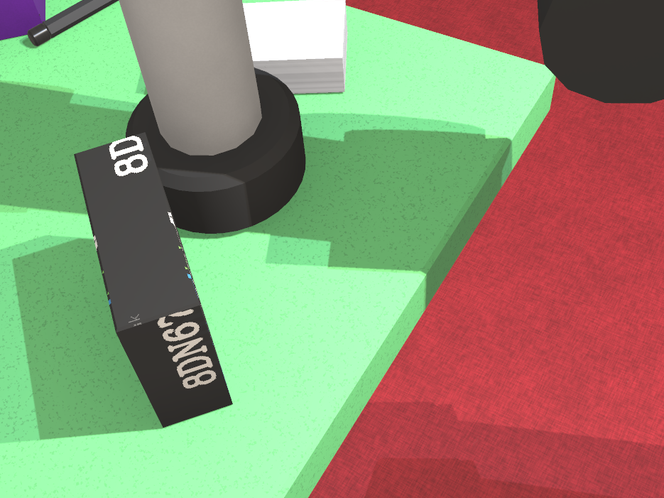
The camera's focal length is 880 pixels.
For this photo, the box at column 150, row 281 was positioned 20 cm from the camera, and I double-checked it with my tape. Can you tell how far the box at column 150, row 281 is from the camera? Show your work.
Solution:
Distance ≈ 20.0 cm (as stated)
Answer: 20.0 cm
